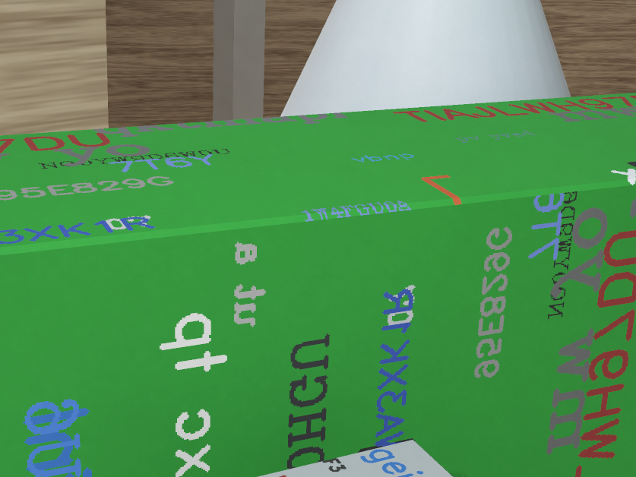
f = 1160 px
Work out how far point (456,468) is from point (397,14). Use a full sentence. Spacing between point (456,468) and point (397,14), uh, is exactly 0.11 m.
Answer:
A straight line from point (456,468) to point (397,14) would be 0.11 m long.
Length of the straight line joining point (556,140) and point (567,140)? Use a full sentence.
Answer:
The distance from point (556,140) to point (567,140) is 0.002 m.
